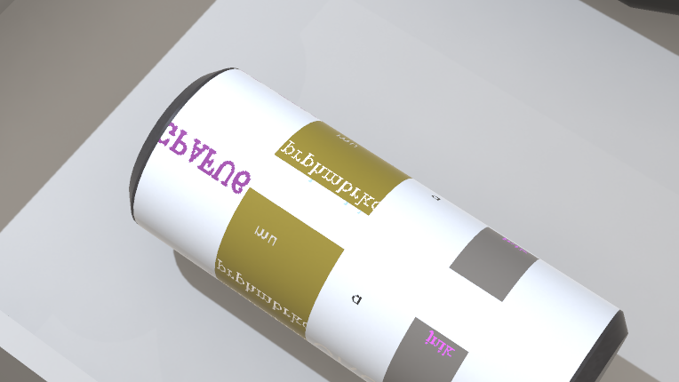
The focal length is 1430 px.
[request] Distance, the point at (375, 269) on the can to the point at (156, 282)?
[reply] 3.2in.
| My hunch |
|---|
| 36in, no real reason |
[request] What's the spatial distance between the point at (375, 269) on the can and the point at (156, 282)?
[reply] 3.2in.
